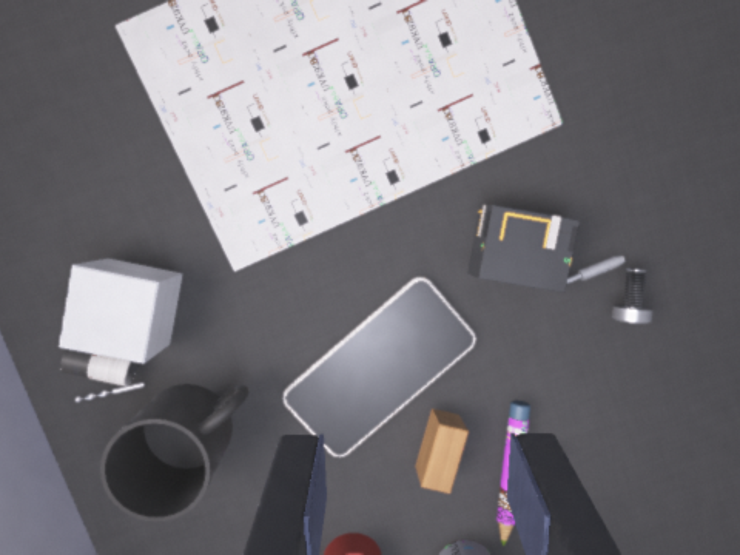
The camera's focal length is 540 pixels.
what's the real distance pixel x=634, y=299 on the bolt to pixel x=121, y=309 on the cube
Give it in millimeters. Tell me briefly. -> approx 400 mm
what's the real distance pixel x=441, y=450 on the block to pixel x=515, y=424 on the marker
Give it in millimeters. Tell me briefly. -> Just about 72 mm.
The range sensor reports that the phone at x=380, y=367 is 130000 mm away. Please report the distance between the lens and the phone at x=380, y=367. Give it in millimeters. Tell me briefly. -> That 130000 mm doesn't fit this picture. I'd estimate 453 mm.
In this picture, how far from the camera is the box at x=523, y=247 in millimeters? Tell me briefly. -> 415 mm.
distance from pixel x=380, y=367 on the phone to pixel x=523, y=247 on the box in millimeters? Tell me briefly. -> Roughly 152 mm.
